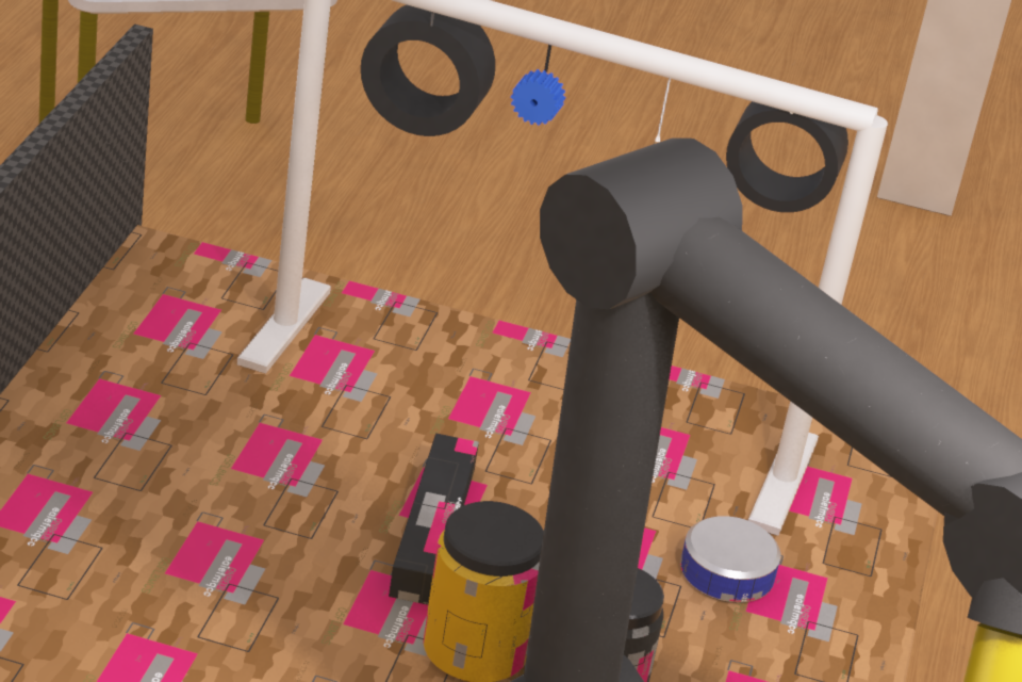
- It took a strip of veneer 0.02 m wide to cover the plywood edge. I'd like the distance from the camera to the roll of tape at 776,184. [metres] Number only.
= 2.12
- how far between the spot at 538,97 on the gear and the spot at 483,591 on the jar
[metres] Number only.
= 0.46
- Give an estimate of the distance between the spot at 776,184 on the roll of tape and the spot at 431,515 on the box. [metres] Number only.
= 0.42
